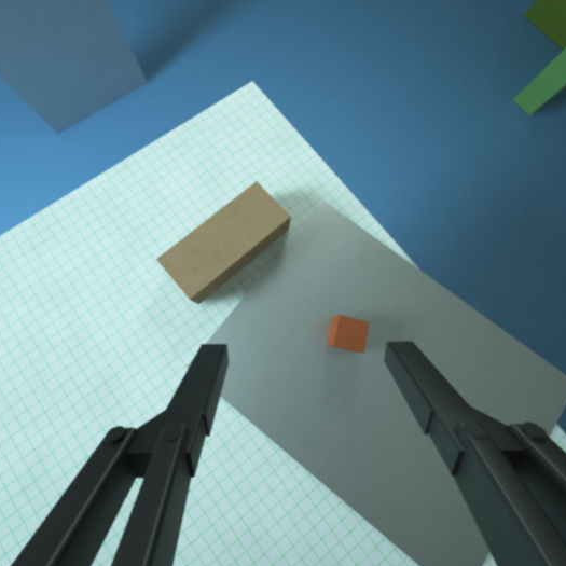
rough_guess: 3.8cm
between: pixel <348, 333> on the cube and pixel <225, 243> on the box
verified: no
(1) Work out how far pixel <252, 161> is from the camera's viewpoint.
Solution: Pixel <252, 161> sits about 43.9cm away.
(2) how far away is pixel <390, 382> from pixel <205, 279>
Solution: It's about 28.5cm.
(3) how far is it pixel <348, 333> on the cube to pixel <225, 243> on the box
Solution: Roughly 19.8cm.
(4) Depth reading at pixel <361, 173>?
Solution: I'd estimate 125.8cm.
